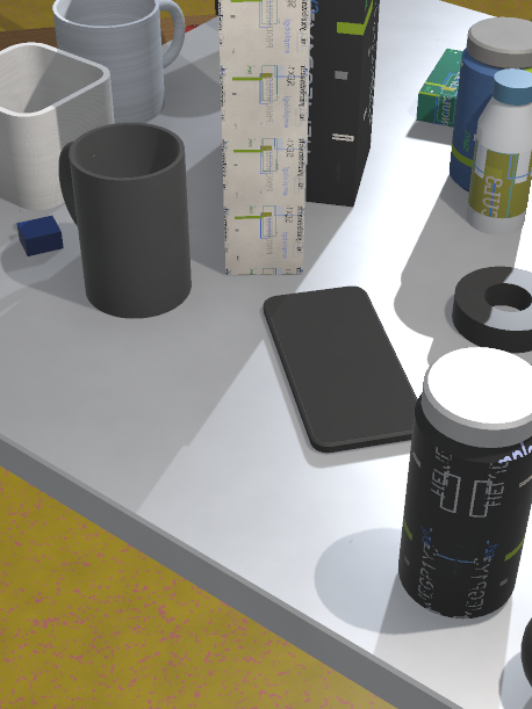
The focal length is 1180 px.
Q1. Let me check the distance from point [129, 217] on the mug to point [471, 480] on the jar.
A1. 31.1 centimetres.

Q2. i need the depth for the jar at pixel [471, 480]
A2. 53.5 centimetres.

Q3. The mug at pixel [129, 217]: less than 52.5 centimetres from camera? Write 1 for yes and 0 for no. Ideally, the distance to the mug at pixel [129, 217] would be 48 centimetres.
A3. 0.

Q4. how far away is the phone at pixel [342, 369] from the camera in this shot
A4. 74.4 centimetres.

